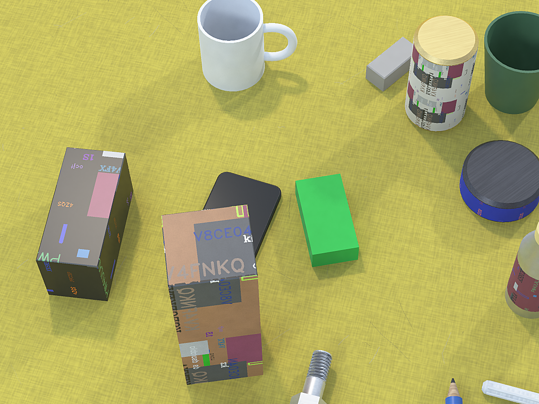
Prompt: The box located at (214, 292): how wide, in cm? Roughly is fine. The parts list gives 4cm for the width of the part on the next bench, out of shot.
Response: roughly 7cm

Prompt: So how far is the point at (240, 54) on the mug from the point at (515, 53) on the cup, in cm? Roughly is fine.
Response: It comes to 30cm.

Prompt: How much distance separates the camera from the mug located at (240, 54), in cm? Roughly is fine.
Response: I'd say 127cm.

